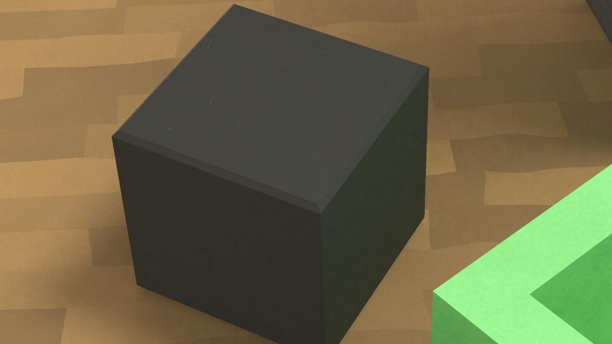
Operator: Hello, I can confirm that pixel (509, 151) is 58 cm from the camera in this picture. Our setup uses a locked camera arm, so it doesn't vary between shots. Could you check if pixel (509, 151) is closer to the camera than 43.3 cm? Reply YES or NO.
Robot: NO.
